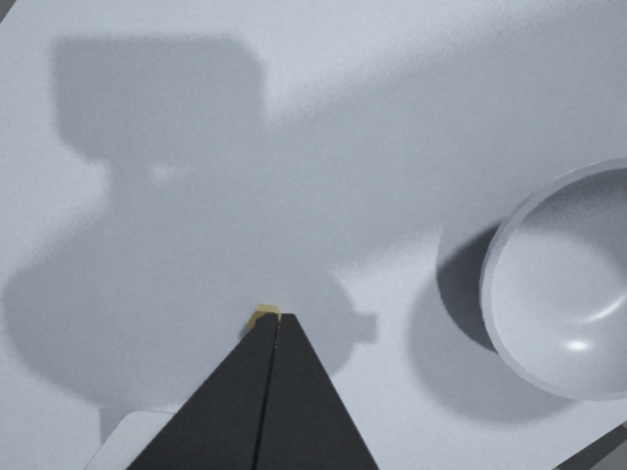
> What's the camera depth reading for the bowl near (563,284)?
0.145 m
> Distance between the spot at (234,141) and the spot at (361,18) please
0.061 m
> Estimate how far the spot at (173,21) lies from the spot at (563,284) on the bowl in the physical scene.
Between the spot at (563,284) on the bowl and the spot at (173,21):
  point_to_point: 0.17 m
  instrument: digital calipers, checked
0.17 m
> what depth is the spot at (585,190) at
0.132 m
